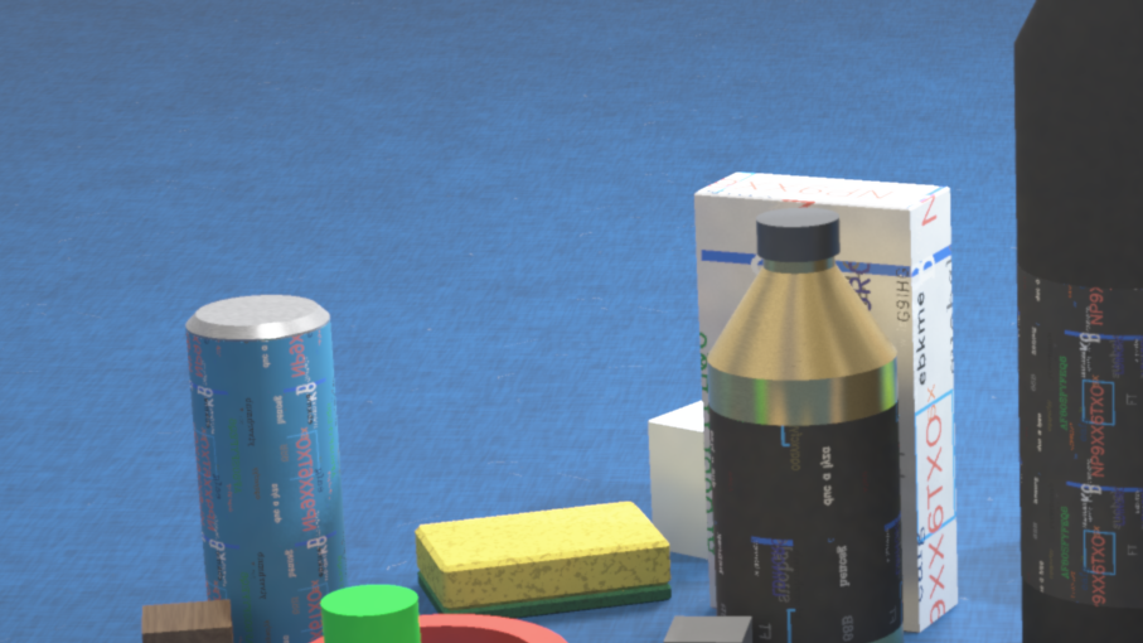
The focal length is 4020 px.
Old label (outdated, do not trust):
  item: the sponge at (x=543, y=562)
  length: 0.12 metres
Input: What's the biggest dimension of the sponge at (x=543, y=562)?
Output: 0.1 metres
